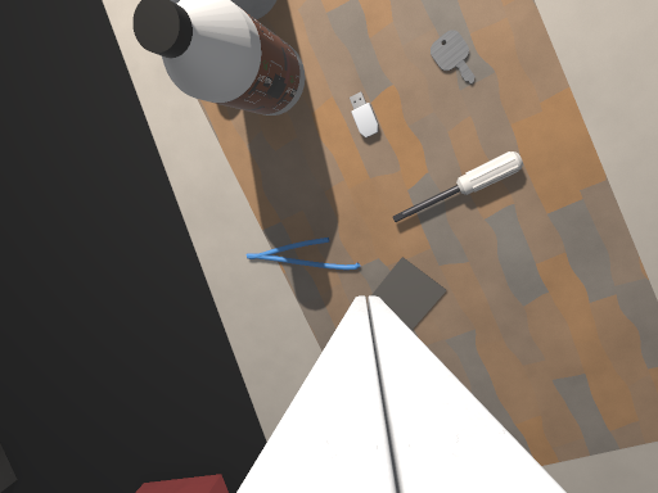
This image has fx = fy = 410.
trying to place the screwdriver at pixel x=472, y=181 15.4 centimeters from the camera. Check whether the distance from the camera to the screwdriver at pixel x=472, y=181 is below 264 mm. no
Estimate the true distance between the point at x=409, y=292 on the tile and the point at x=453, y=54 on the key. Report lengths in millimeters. 213
